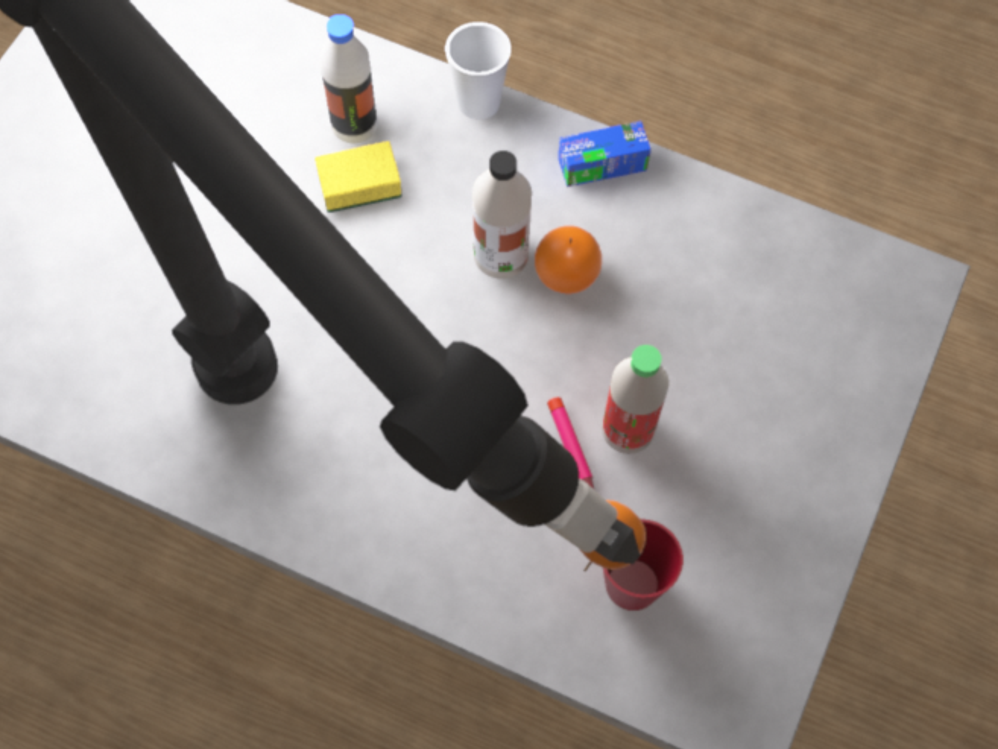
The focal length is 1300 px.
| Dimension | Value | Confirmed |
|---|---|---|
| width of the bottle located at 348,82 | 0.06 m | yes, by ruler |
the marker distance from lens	1.59 m
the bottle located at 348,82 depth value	1.65 m
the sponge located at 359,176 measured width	0.1 m
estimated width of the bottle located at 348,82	0.06 m
